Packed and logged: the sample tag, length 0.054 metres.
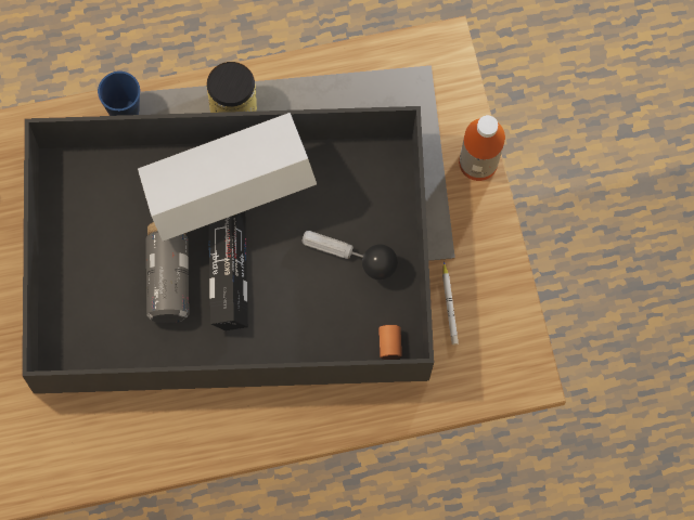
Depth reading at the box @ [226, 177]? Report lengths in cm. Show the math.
True size ≈ 24.4 cm
Edge pixels: (148, 205), (303, 148)
Apparent size = √((303 - 148)² + (205 - 148)²) = 165 px
Focal length ≈ 1920 px
Depth = focal length × true size / apparent size = 1920 × 24.4 / 165 = 283.9 cm
